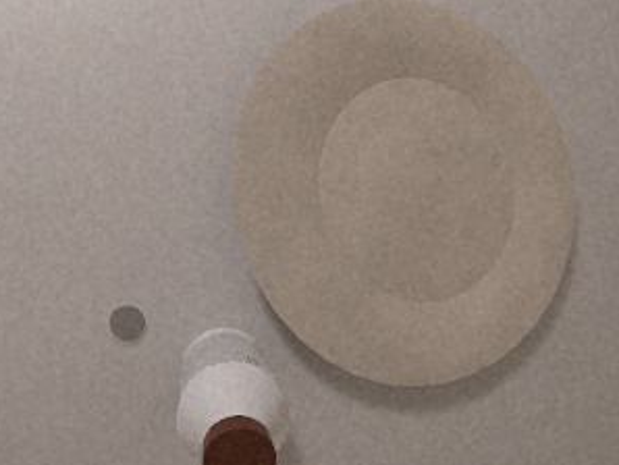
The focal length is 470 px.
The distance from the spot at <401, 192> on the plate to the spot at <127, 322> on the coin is 19.6 centimetres.
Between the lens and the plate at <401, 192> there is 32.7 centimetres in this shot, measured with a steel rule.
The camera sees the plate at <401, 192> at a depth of 32.7 centimetres.
